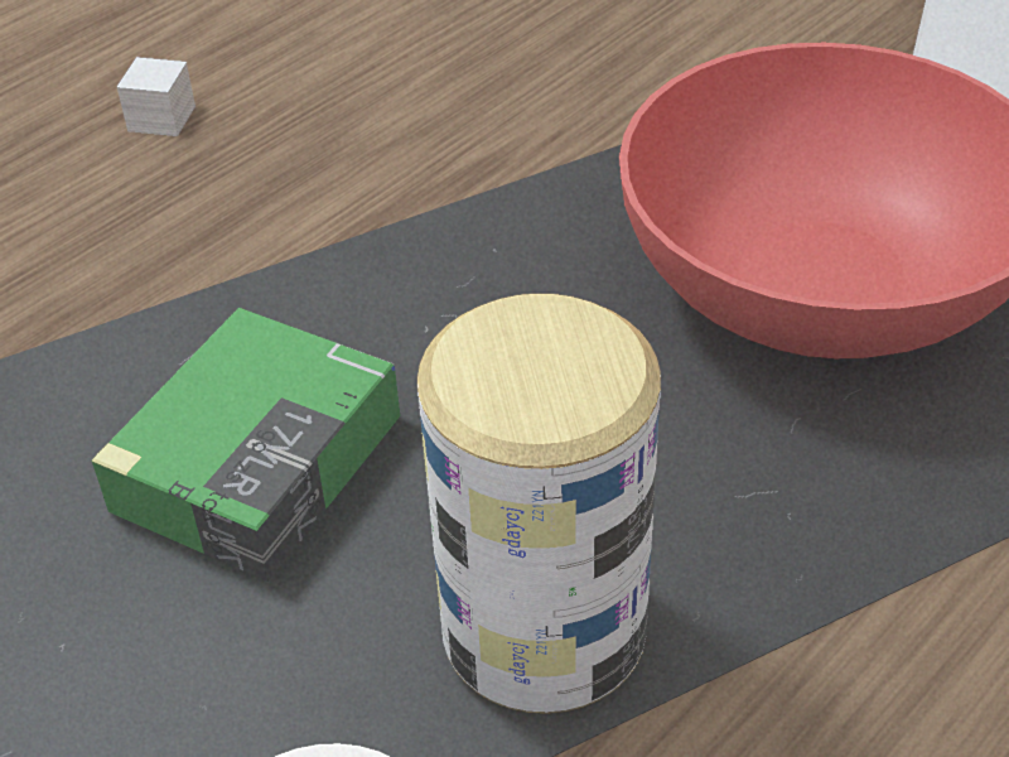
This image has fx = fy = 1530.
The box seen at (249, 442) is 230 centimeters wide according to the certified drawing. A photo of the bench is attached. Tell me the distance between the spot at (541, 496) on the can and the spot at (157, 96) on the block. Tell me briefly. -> Estimated: 36.8 centimeters.
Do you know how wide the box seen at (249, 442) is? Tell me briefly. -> It looks closer to 7.3 centimeters, so I'd double-check that 230 centimeters.
